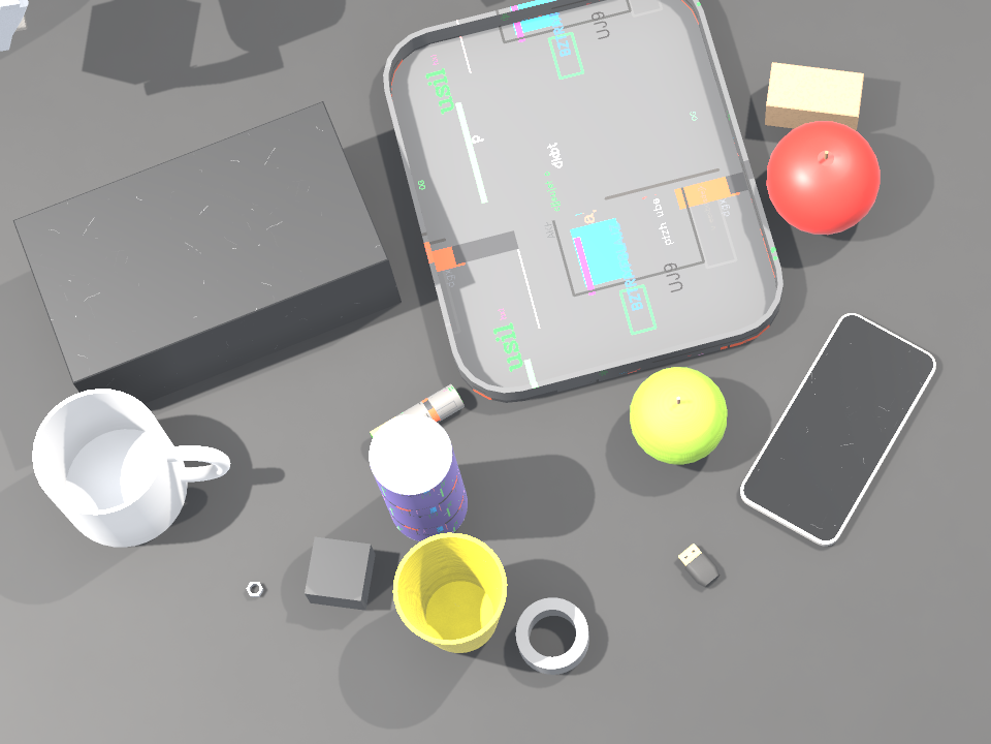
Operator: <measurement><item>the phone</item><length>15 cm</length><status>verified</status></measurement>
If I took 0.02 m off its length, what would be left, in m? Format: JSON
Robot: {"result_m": 0.13}
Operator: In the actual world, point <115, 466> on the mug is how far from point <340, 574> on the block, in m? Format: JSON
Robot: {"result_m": 0.18}
